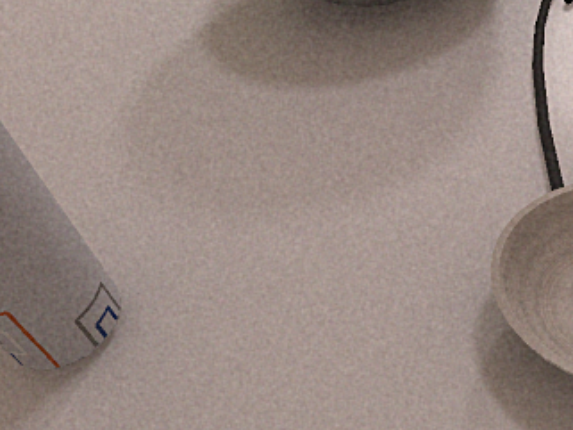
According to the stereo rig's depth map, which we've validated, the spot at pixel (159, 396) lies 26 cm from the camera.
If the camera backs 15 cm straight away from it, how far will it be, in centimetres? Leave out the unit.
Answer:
41
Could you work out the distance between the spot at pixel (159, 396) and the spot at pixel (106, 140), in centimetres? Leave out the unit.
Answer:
19.2
